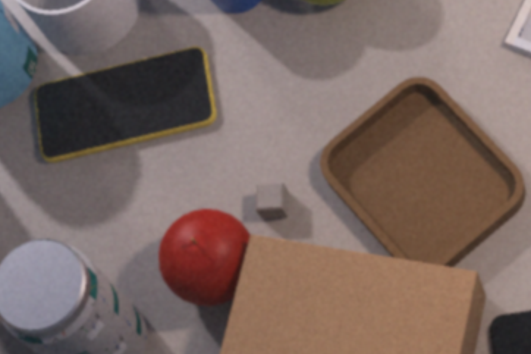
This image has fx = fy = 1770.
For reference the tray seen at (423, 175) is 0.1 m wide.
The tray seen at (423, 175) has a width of 0.1 m.
